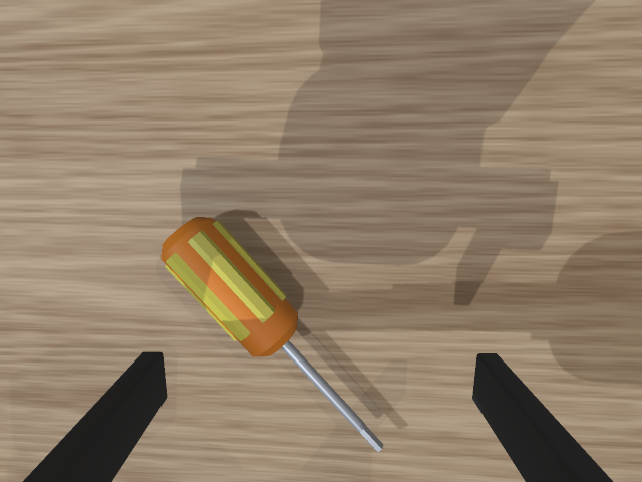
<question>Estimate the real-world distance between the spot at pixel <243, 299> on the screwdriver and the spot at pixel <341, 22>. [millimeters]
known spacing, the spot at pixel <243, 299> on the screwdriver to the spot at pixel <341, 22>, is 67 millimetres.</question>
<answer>It comes to 67 millimetres.</answer>
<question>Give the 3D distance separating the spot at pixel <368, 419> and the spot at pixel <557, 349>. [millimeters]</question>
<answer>Straight line: 54 millimetres.</answer>
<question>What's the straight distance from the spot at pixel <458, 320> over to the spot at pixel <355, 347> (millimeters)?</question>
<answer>28 millimetres</answer>
